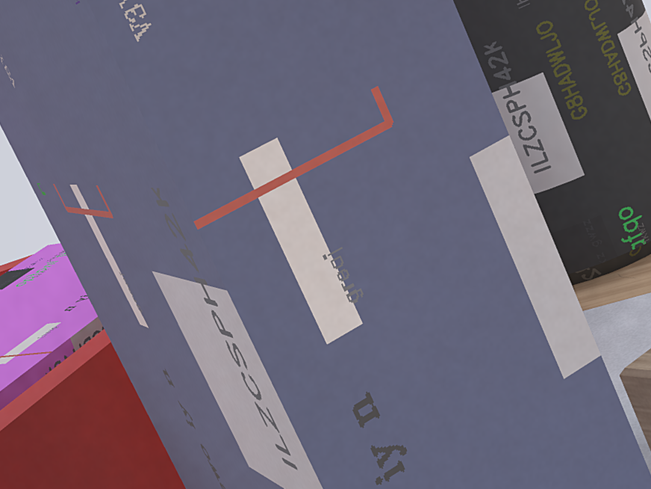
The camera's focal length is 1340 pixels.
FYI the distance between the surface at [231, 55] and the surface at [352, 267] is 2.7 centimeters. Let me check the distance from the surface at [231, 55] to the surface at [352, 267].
2.7 centimeters
